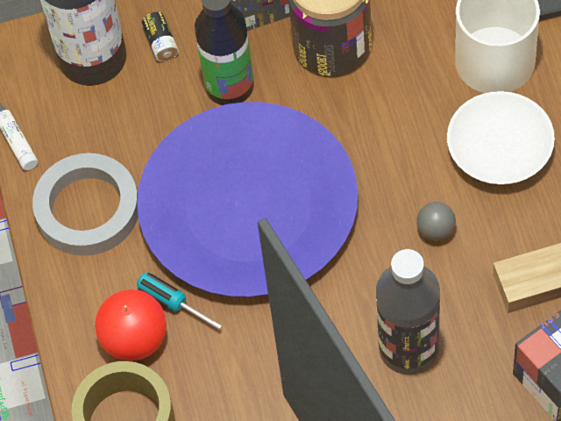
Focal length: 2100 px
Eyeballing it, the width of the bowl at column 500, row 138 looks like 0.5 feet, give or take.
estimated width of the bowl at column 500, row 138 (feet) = 0.4
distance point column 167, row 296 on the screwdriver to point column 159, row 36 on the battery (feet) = 1
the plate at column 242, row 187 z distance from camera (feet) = 7.3
